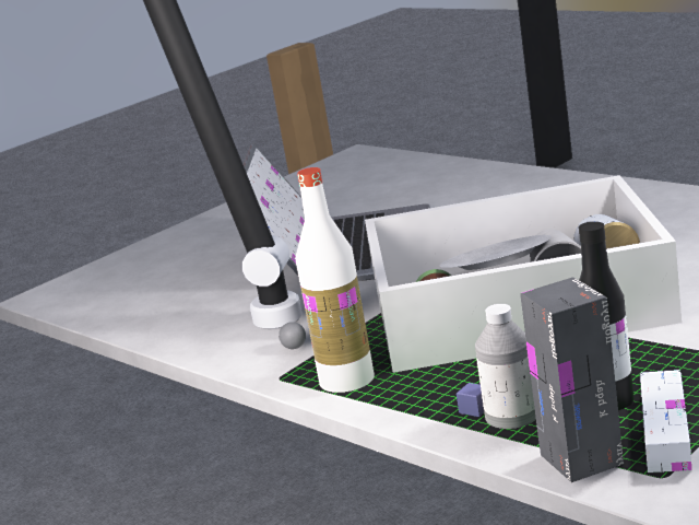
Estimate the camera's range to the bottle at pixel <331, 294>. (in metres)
Depth: 1.7 m.
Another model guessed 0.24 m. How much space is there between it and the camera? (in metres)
Looks like 1.7 m.
